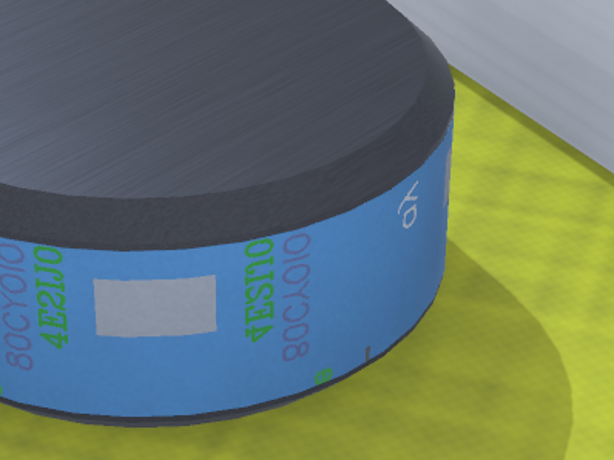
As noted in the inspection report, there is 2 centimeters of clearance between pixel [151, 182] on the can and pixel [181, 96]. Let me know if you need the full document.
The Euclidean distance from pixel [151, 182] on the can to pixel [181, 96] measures 2 centimeters.
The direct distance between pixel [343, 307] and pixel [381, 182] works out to 1.5 centimeters.
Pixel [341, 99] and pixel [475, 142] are 5.8 centimeters apart.
